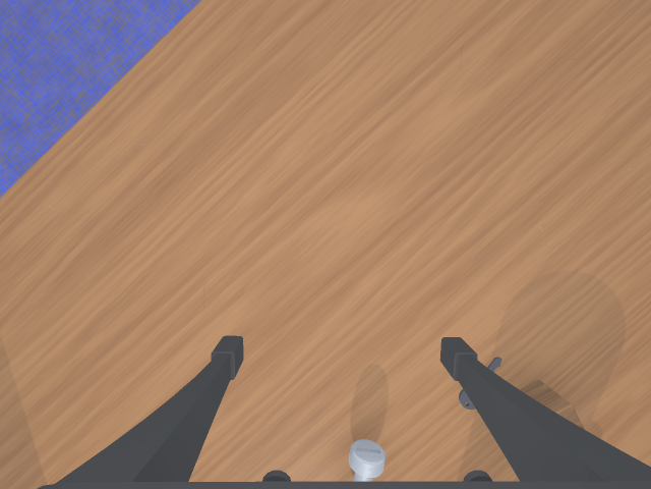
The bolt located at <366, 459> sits 11 inches from the camera.
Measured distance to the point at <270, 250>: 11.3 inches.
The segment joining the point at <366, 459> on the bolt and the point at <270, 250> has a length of 7.6 inches.
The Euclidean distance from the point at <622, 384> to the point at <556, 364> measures 2.7 inches.
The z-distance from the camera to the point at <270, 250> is 11.3 inches.
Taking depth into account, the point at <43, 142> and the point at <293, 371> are 38.2 inches apart.
